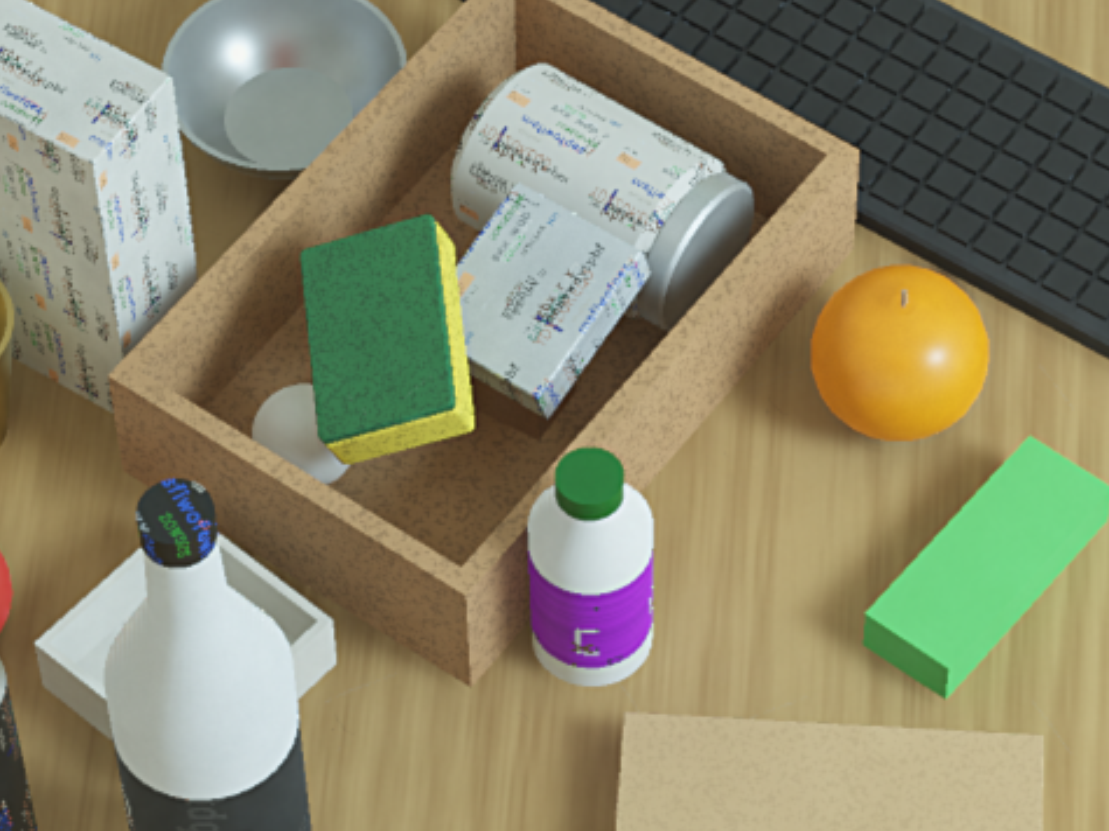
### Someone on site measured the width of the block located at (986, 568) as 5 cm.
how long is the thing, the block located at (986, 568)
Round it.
13 cm

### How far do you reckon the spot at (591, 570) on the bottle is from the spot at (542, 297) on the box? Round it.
15 cm

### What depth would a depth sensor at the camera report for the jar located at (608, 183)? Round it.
212 cm

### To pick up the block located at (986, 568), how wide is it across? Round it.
5 cm

